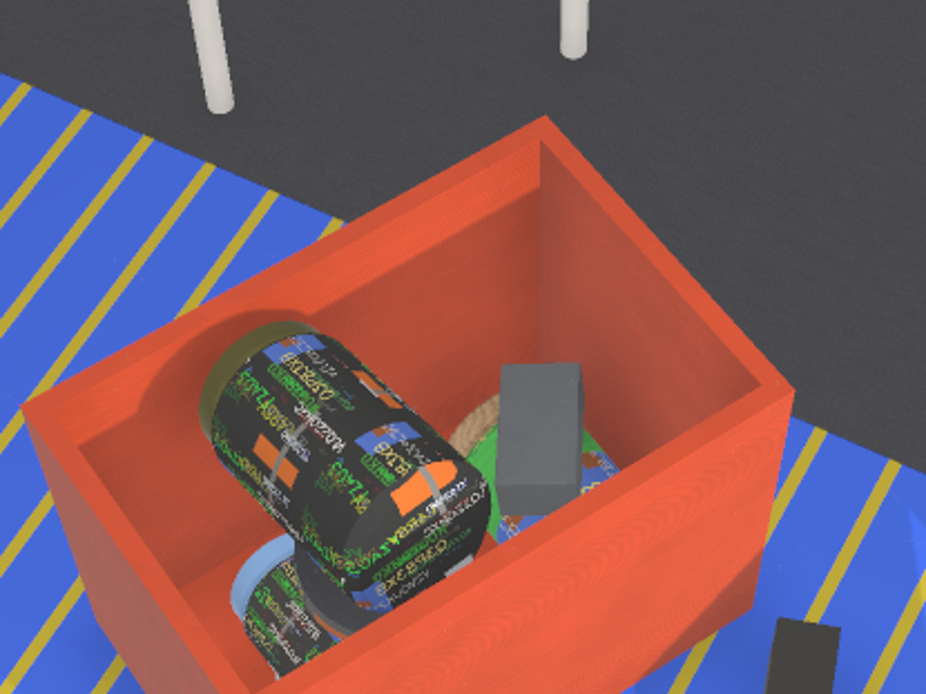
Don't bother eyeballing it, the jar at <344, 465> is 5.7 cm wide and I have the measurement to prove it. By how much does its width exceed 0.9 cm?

4.8 cm

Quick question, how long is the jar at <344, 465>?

11.1 cm

